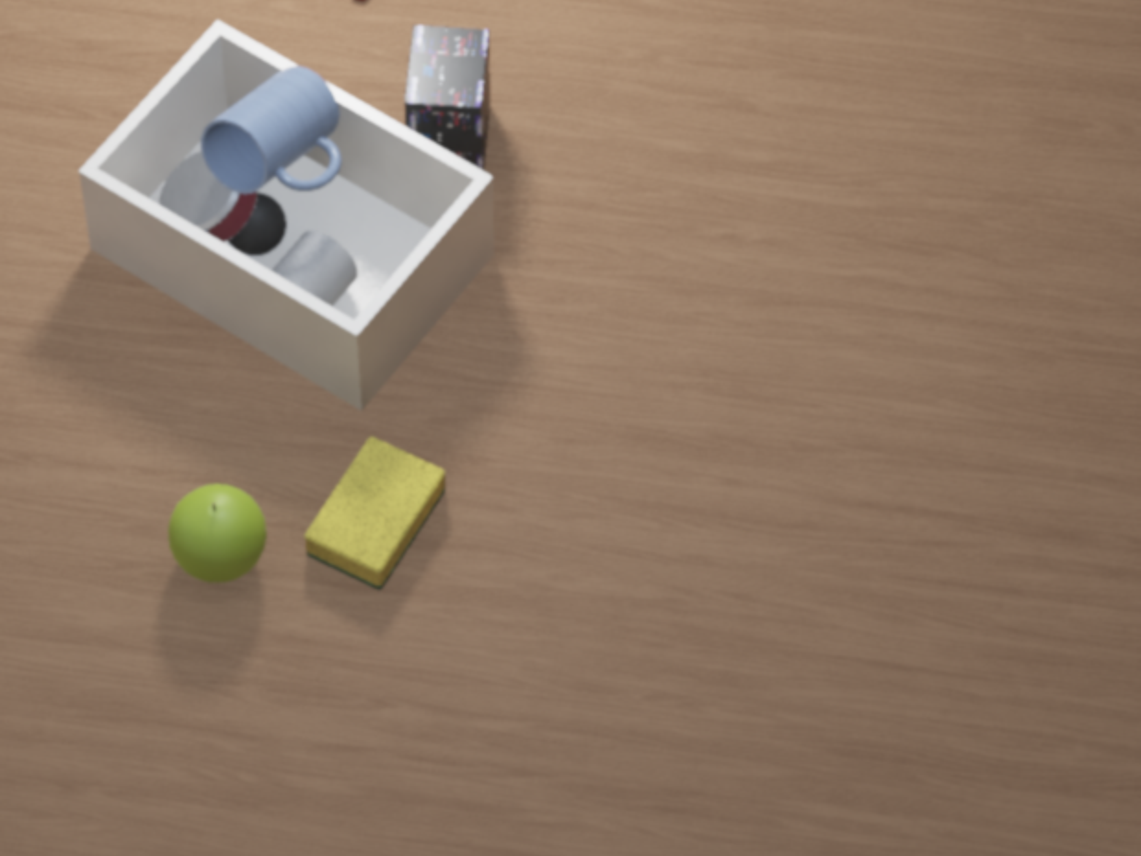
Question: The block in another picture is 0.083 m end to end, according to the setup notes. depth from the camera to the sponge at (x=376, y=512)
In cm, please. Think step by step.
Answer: Physical size ≈ 11.8 cm
Edge pixels: (338, 570), (411, 457)
Size in pixels = √((411 - 338)² + (570 - 457)²) = 135 px
Focal length ≈ 4660 px
Depth = focal length × physical size / size in pixels = 4660 × 11.8 / 135 = 407.3 cm
